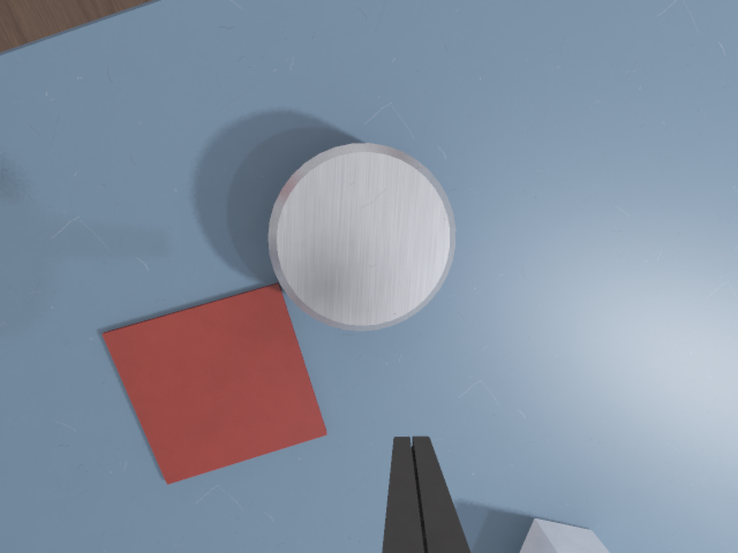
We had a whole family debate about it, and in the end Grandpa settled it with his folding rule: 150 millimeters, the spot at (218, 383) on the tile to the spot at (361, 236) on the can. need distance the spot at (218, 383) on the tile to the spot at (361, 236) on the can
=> 150 millimeters
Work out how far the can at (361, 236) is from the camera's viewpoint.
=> 258 millimeters
